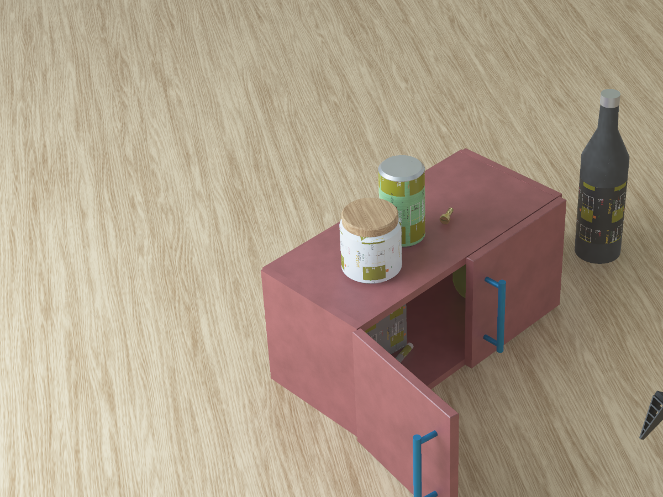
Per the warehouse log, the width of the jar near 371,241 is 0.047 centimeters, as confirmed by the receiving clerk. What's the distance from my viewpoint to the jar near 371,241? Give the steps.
0.047 centimeters can't be right, so I'll go by the picture.
Physical size: about 8.4 cm
Edges: (340, 241), (401, 239)
Size in the image = sqrt((401 - 340)^2 + (241 - 239)^2) = 61 px
Focal length: about 1400 px
Distance = focal length * physical size / size in the image = 1400 * 8.4 / 61 = 192.8 cm
